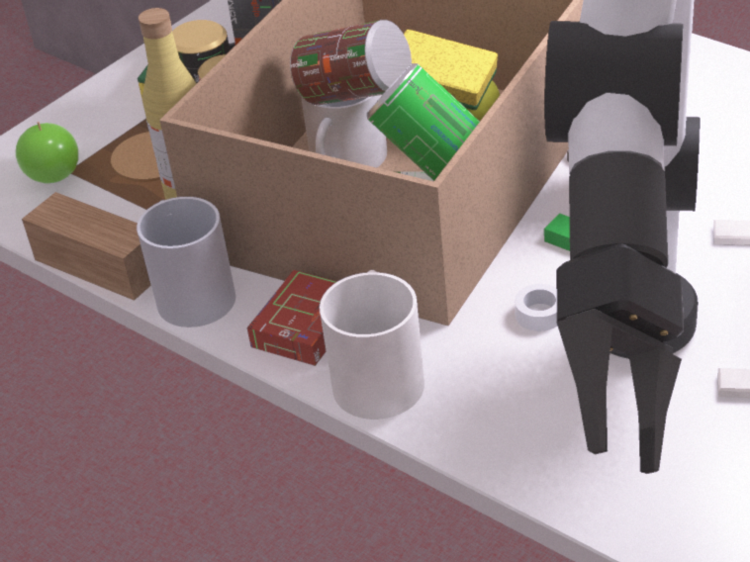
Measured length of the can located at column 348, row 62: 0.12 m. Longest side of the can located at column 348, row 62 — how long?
The overall length of the can located at column 348, row 62 works out to 0.12 m.
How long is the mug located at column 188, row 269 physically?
Along its longest axis, the mug located at column 188, row 269 measures 0.12 m.
